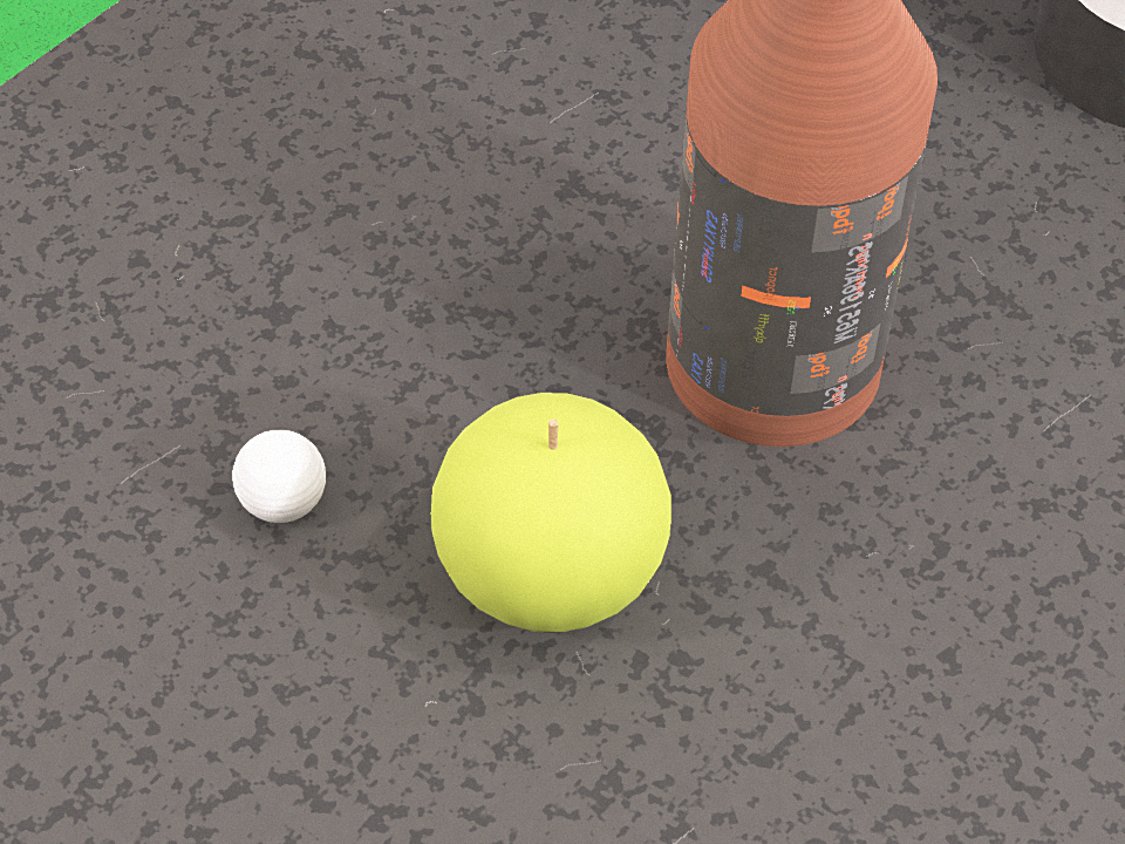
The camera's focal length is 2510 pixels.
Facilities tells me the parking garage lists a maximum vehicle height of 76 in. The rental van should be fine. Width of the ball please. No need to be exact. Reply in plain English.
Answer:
My estimate is 1 in.
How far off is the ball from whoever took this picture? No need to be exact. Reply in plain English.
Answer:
I'd say 27 in.
